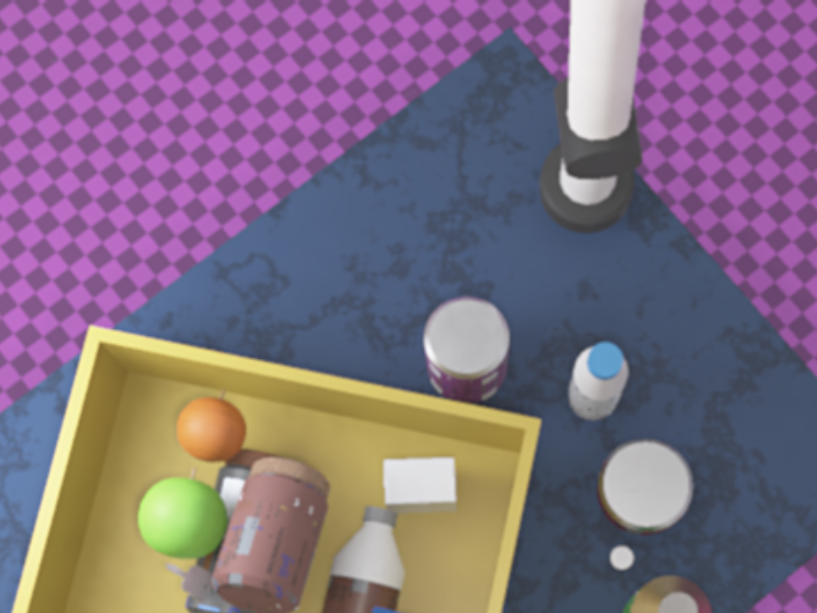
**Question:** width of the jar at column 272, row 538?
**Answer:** 0.07 meters.

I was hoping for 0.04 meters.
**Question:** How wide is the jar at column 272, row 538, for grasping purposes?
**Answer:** 0.07 meters.

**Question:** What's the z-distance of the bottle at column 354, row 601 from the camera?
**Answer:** 1.37 meters.

